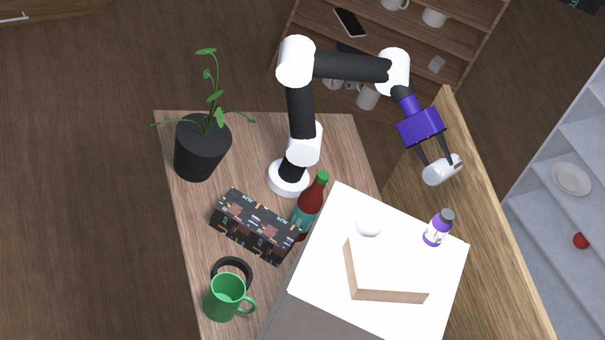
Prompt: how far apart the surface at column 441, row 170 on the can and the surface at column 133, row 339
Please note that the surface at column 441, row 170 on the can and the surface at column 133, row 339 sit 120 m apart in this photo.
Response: I think there's been a mix-up: it looks like 125 cm, not 120 m.

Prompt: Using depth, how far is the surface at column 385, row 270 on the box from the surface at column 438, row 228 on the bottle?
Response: Just about 17 cm.

